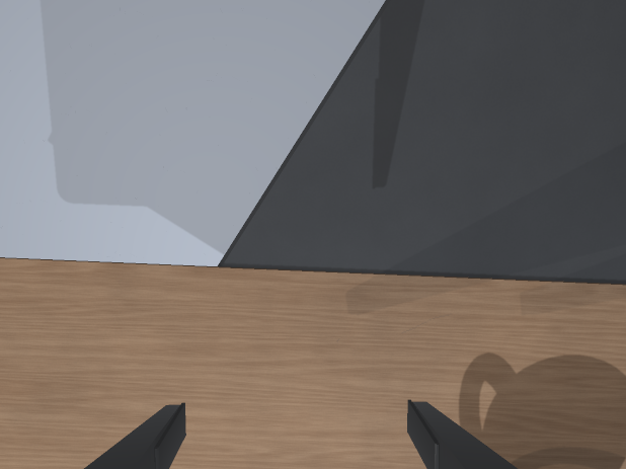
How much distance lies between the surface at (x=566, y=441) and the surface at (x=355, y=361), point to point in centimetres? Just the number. 12.4
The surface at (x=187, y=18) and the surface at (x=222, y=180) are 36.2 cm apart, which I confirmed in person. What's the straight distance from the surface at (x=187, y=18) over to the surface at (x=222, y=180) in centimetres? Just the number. 36.2
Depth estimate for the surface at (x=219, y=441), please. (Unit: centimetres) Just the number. 19.5
